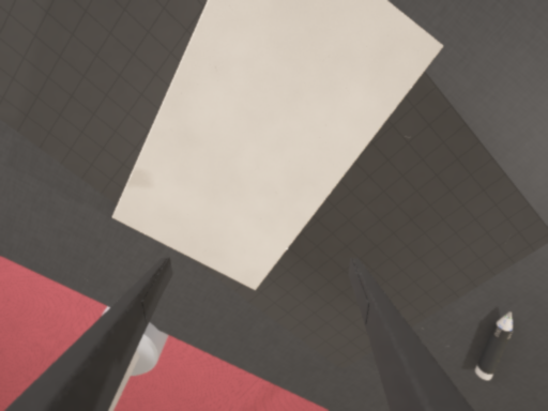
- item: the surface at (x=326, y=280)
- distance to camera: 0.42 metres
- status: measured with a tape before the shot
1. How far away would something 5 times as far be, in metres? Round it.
2.1
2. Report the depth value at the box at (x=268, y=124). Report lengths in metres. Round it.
0.24
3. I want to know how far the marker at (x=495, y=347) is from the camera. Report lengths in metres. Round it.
0.44
